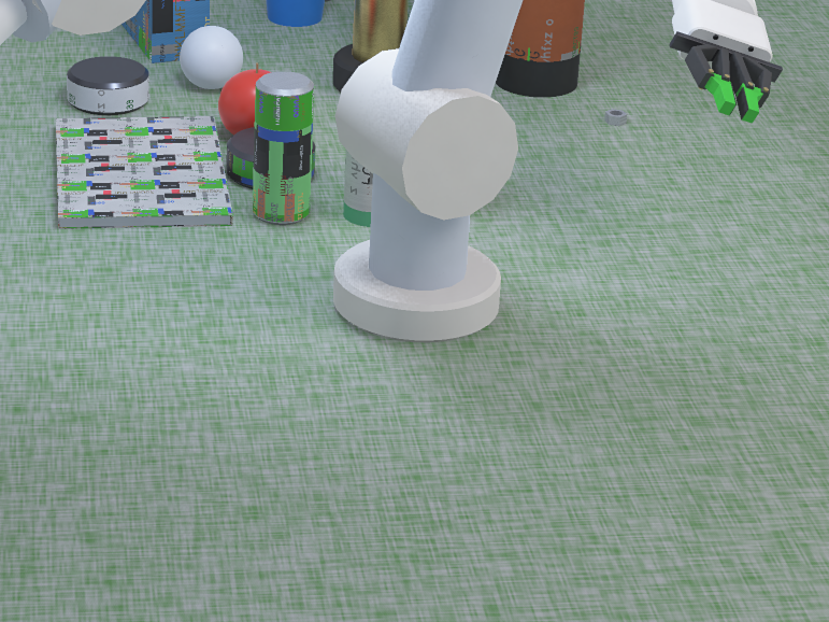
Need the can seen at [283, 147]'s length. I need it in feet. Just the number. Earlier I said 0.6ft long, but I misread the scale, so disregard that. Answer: 0.5
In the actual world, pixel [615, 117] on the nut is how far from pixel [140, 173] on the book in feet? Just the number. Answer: 1.7
